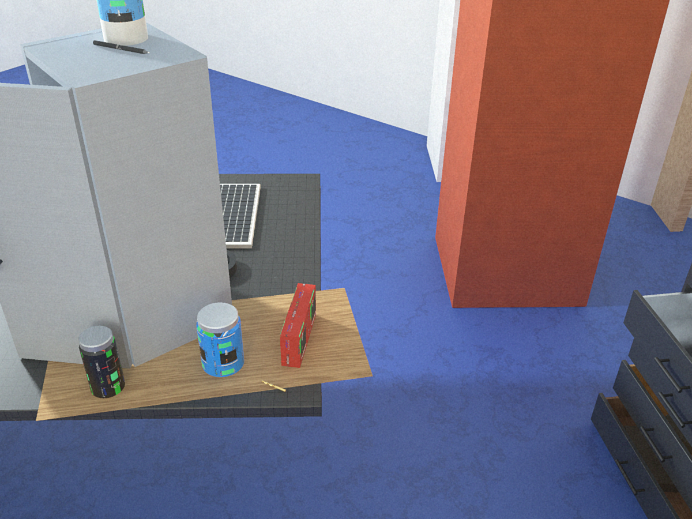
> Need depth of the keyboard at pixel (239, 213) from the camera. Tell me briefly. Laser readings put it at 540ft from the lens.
Roughly 6.1ft. The 540ft figure must have the wrong number or unit.
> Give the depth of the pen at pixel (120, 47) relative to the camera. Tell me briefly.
The camera is 3.9ft from the pen at pixel (120, 47).
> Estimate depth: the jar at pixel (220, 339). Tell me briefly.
Looks like 4.3ft.
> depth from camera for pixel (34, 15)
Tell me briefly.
Looks like 15.4ft.
